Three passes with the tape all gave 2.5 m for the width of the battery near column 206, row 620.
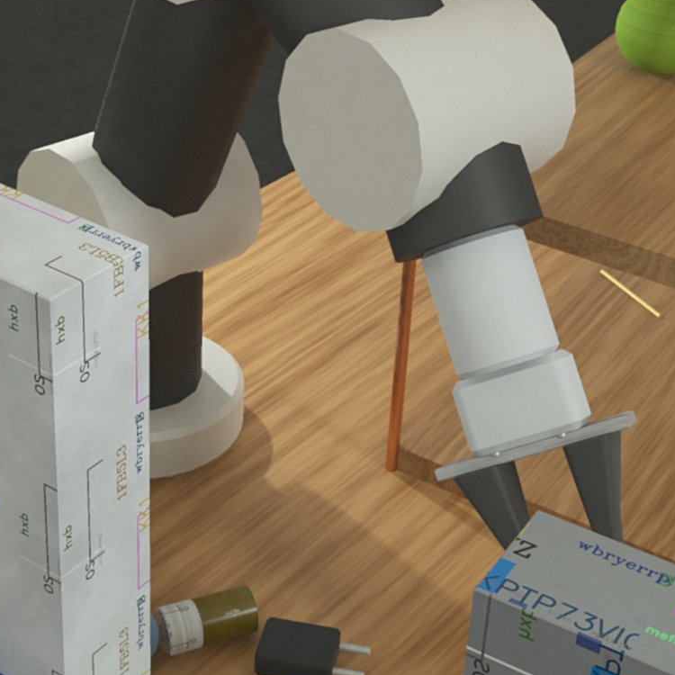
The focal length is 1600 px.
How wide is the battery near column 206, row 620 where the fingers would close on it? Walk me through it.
2.5 m can't be right, so I'll go by the picture.
Depth ≈ 84.7 cm
Edges: (200, 596), (213, 642)
Apparent size = √((213 - 200)² + (642 - 596)²) = 48 px
Physical size = depth · apparent size / focal length = 84.7 · 48 / 1600 = 2.5 cm
